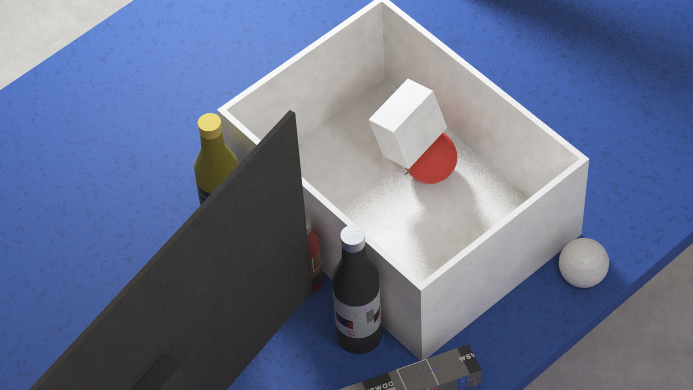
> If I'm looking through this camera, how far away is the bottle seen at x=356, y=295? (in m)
roughly 2.37 metres
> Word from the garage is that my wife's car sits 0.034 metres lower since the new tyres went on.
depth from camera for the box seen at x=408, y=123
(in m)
roughly 2.52 metres
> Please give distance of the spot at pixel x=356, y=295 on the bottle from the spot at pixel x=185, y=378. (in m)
roughly 0.26 metres
